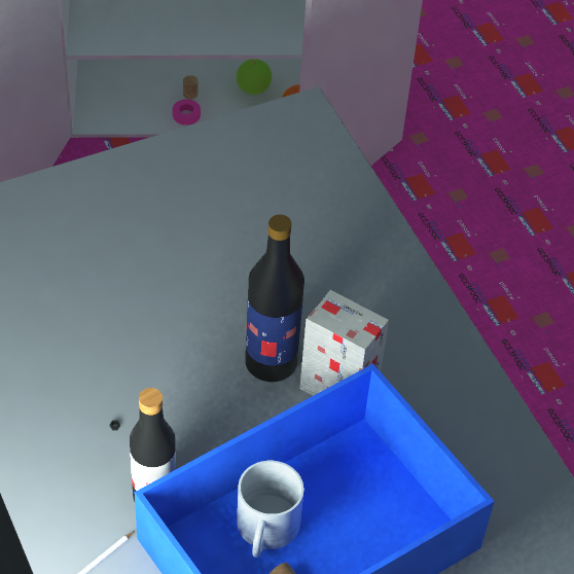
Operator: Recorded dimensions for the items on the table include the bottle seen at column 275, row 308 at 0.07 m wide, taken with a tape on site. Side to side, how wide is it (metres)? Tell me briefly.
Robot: 0.07 m wide.
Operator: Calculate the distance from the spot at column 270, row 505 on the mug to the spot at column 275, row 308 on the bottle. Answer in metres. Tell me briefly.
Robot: 0.26 m
